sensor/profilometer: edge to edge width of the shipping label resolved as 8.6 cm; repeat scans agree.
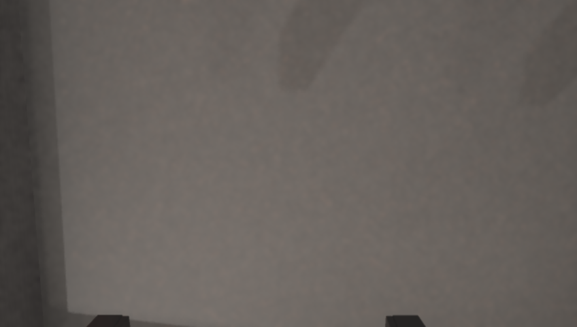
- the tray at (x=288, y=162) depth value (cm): 14.3
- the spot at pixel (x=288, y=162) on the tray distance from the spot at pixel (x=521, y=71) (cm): 9.3
